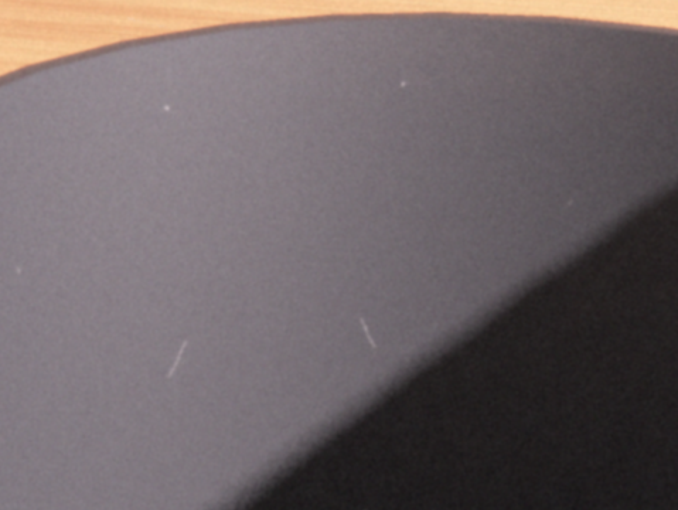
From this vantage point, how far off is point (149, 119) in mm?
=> 434
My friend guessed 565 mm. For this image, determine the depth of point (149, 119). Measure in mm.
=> 434
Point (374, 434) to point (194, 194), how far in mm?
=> 55
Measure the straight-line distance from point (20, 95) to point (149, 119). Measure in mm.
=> 26
